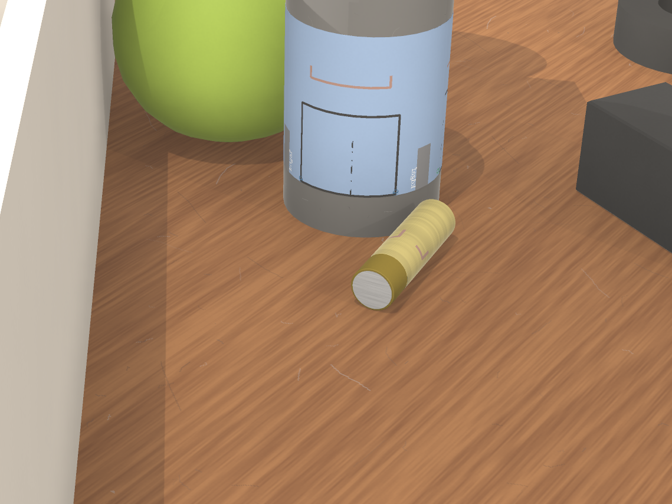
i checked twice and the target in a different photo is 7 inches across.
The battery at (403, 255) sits 17 inches from the camera.
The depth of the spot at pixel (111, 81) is 22 inches.
